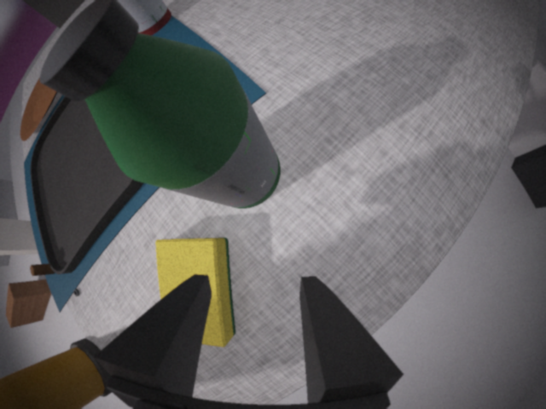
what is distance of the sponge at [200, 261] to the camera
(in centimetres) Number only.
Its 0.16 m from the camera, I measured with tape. 16
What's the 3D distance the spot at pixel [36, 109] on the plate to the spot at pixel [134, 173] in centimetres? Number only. 57.4
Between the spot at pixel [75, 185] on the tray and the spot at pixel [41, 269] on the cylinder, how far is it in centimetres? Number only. 13.9
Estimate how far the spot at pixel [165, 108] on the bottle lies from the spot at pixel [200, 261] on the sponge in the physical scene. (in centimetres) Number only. 12.5
